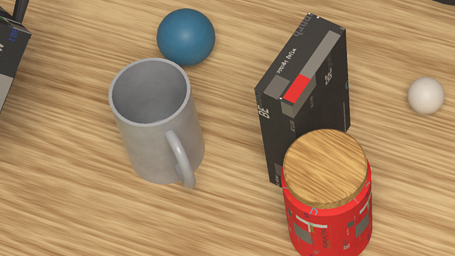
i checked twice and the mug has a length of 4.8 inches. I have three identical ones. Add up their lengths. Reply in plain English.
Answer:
That comes to 14.4 inches.
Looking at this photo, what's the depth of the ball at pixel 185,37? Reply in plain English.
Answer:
That's 47 inches.
